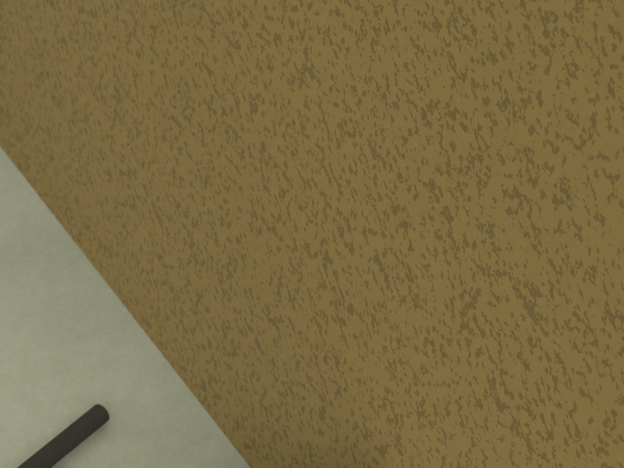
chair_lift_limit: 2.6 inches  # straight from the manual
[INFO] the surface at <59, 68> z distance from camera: 16.7 inches
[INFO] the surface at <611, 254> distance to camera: 9.7 inches
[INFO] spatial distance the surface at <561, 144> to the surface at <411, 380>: 2.6 inches
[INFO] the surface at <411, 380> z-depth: 12.1 inches
